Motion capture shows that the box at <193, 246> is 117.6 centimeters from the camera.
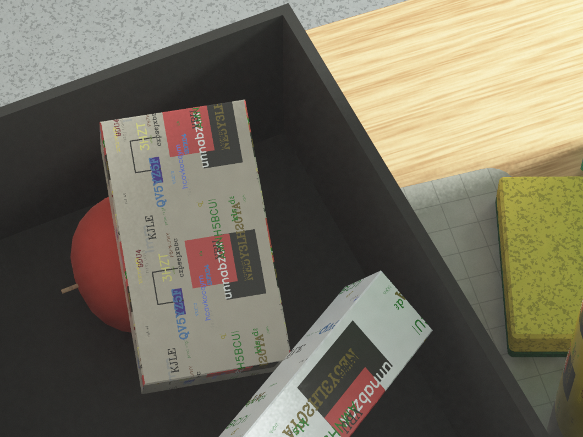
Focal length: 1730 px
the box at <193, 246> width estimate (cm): 10.3
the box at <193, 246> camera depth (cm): 117.6
